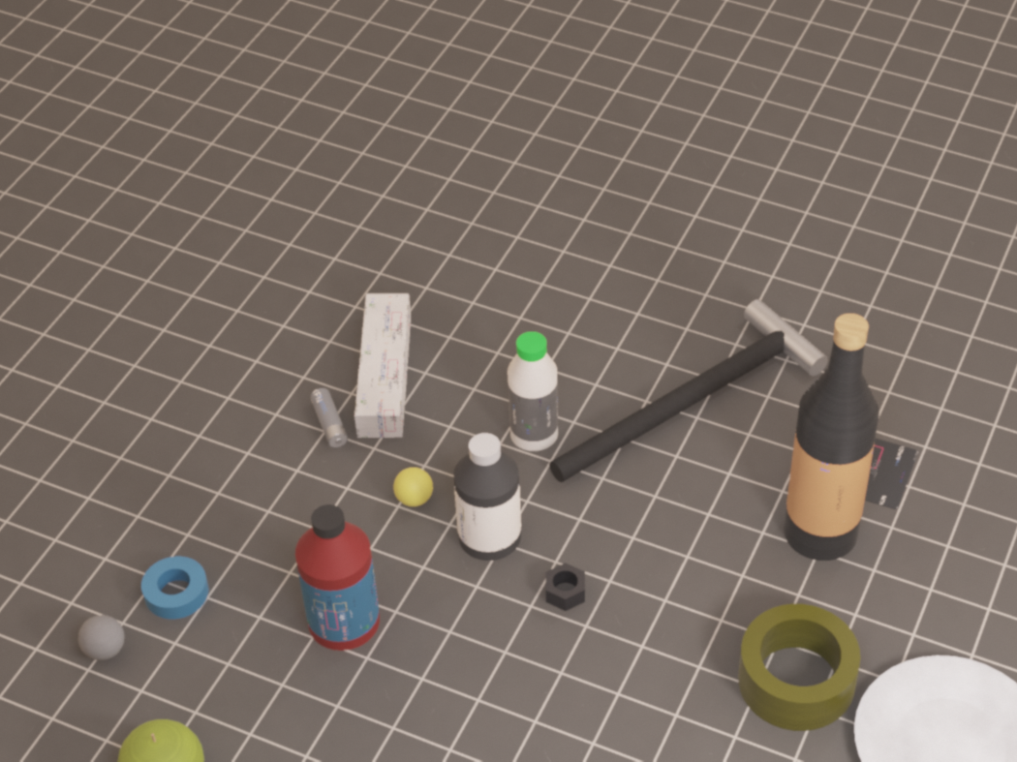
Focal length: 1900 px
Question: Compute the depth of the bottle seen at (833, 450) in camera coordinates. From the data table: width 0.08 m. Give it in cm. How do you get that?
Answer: Actual size = 8.0 cm (your figure)
Edges: (796, 431), (874, 442)
Apparent size = √((874 - 796)² + (442 - 431)²) = 79 px
Depth = focal length · actual size / apparent size = 1900 · 8.0 / 79 = 192.4 cm
